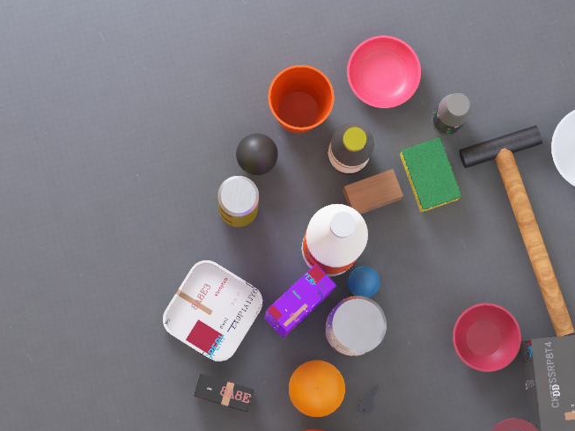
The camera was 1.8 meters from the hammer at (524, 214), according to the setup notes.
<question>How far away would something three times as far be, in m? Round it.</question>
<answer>5.4 meters</answer>
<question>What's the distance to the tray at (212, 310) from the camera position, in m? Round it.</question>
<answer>about 1.8 meters</answer>
